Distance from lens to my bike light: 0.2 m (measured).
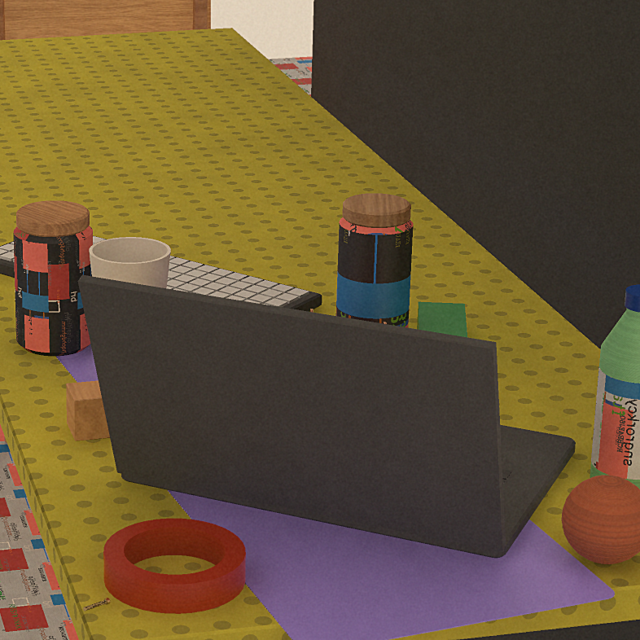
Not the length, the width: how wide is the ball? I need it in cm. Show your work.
Distance ≈ 150.8 cm
Edge pixels: (575, 487), (639, 552)
Size in the image = √((639 − 575)² + (552 − 487)²) = 91 px
Focal length ≈ 2030 px
Real size = distance × size in the image / focal length = 150.8 × 91 / 2030 = 6.8 cm
